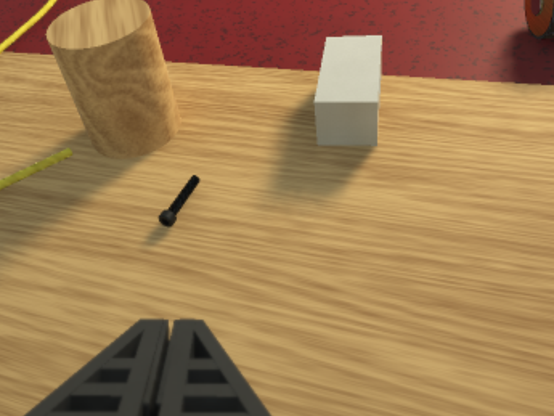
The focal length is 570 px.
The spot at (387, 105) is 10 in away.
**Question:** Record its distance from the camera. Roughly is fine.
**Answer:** 10 in

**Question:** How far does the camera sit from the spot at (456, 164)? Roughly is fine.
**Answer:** Approx. 9 in

